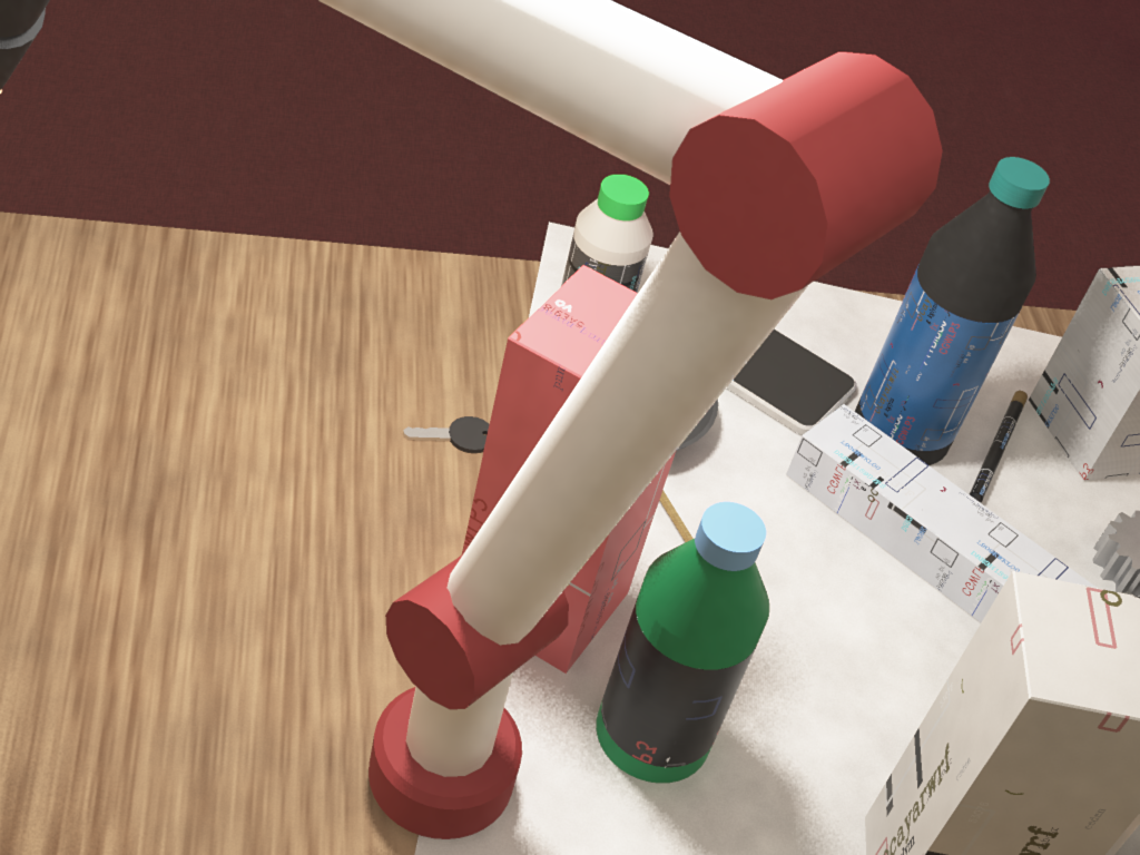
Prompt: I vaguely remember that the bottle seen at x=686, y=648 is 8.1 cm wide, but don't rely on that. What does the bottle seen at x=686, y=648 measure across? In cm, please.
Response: 5.9 cm.

